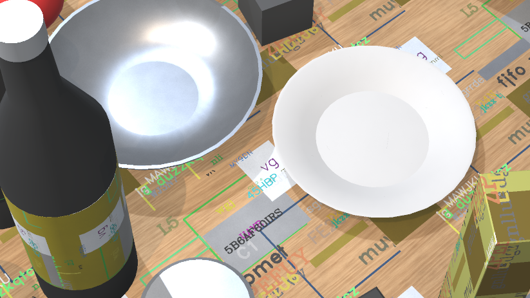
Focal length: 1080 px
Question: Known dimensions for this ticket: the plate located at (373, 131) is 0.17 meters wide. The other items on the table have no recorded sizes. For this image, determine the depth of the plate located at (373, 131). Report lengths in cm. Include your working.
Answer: Actual span ≈ 17.0 cm (your figure)
Endpoints: (272, 131), (475, 131)
Span in the image = 475 - 272 = 203 px
Distance = focal length × actual span / span in the image = 1080 × 17.0 / 203 = 90.4 cm
